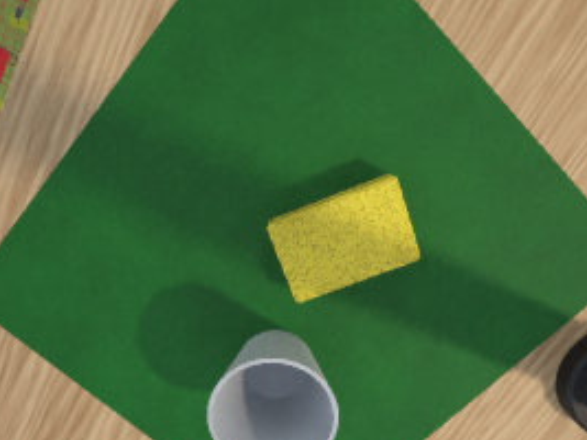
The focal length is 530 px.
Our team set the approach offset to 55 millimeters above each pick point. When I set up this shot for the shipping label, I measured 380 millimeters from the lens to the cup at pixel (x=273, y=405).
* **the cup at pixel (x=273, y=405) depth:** 380 millimeters
